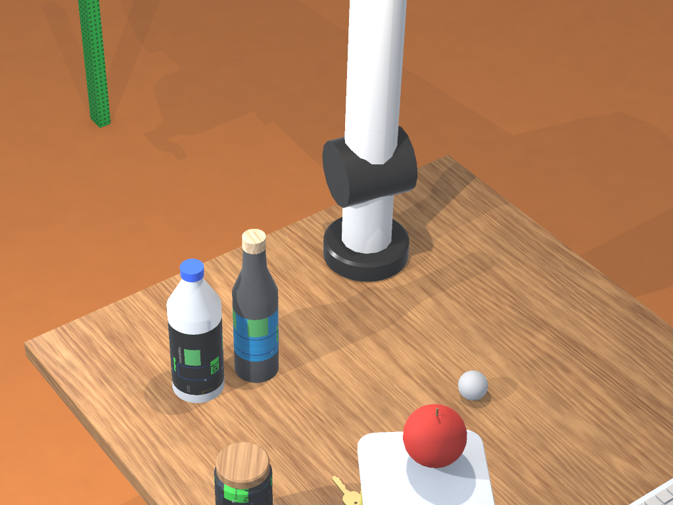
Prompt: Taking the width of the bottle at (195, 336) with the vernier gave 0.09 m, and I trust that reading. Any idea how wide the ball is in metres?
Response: Around 0.05 m.

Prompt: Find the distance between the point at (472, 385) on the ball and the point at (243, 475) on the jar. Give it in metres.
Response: Around 0.5 m.

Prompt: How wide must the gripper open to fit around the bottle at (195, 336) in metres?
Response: 0.09 m.

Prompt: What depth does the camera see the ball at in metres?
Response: Around 2.56 m.

